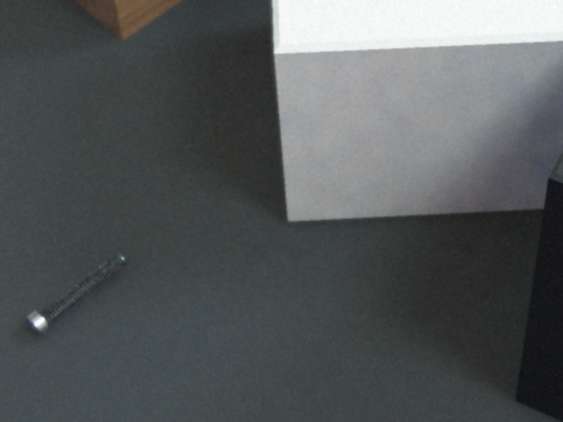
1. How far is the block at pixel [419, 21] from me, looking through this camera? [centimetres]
27.8cm.
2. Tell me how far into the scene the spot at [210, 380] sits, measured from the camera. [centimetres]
30cm.
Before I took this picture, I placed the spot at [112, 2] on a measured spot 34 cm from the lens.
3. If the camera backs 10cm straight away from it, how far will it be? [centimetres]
44cm.
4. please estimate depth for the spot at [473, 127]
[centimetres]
29.5cm.
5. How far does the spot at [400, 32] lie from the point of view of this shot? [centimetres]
27.7cm.
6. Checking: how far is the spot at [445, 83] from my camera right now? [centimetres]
28.4cm.
